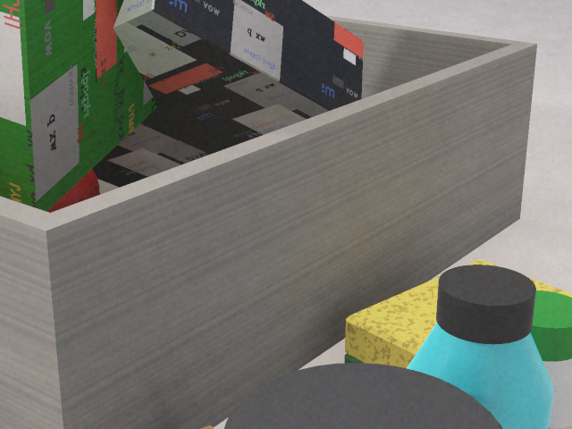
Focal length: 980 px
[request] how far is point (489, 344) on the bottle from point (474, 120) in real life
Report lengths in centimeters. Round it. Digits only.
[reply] 30
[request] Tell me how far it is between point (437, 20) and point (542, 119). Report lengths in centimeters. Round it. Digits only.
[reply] 51
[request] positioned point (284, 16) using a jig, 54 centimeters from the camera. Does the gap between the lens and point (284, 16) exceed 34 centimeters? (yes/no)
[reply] Yes
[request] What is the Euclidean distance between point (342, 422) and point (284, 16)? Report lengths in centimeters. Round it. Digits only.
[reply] 32
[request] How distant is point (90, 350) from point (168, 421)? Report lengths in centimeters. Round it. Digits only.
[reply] 6
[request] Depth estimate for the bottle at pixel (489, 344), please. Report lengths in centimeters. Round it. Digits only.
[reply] 30
